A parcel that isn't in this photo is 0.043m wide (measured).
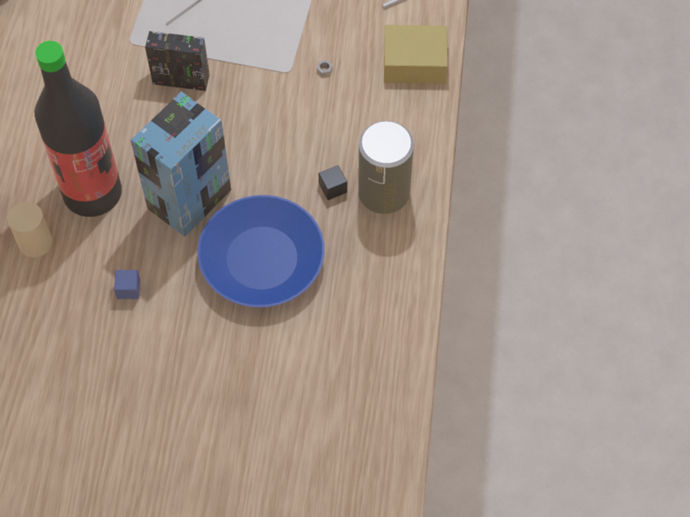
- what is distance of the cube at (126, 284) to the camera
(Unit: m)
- Roughly 1.74 metres
